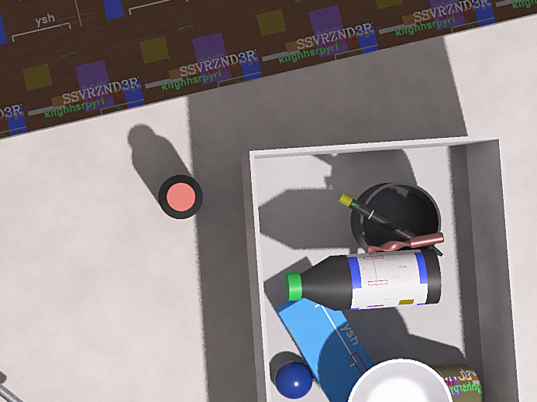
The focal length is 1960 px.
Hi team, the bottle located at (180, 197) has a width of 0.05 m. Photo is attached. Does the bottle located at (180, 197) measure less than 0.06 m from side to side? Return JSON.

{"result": true}

